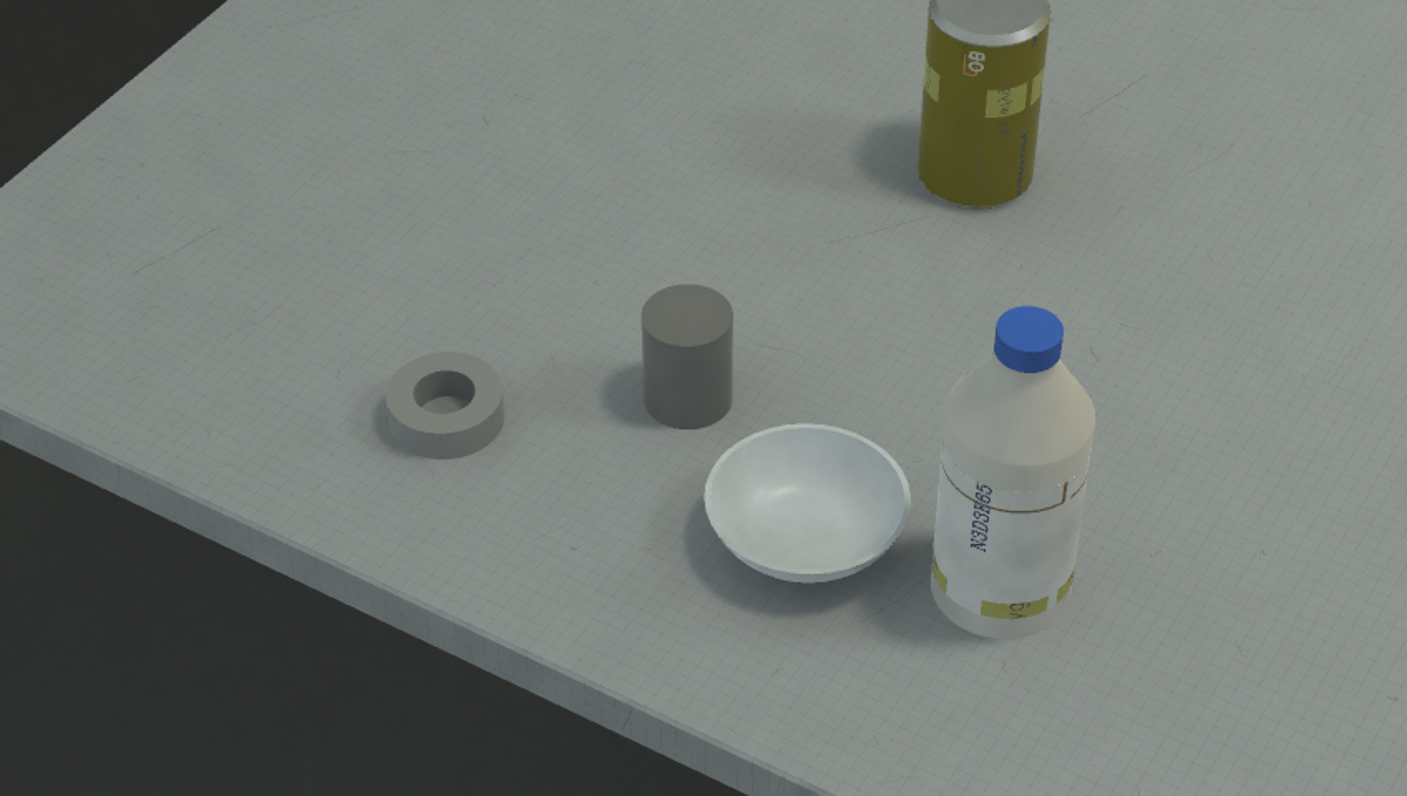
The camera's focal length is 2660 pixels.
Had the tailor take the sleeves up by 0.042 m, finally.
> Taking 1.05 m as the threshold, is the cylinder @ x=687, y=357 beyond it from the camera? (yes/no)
yes
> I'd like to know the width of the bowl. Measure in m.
0.1
